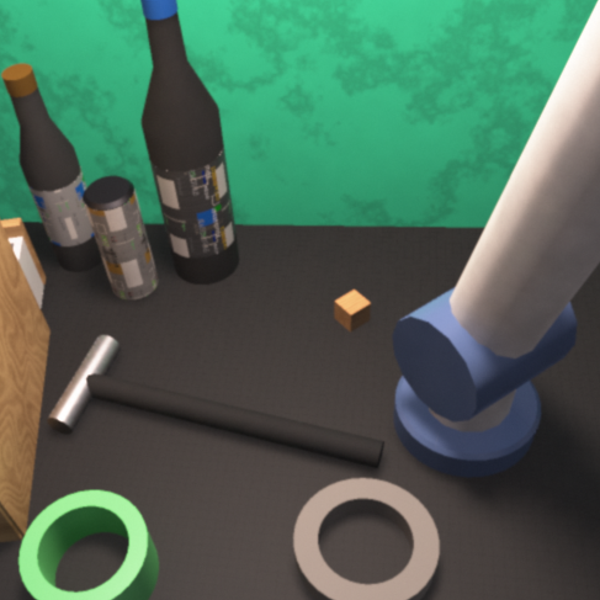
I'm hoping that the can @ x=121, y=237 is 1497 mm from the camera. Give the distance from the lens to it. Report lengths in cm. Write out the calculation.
Physical size ≈ 5.0 cm
Opposite edges: (99, 245), (145, 230)
Size in pixels = √((145 - 99)² + (245 - 230)²) = 48 px
Focal length ≈ 730 px
Distance from the camera = focal length × physical size / size in pixels = 730 × 5.0 / 48 = 76.0 cm
